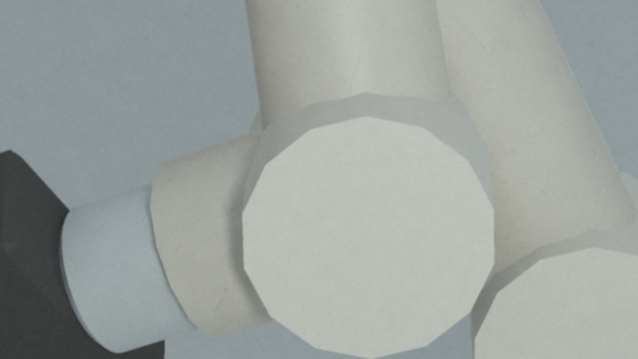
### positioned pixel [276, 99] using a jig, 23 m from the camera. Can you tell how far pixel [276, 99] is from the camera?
It looks closer to 1.37 m, so I'd double-check that 23 m.

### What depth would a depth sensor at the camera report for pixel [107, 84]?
I'd say 2.5 m.

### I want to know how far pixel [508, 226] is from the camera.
Depth: 1.42 m.

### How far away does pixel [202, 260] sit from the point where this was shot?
The camera is 1.38 m from pixel [202, 260].

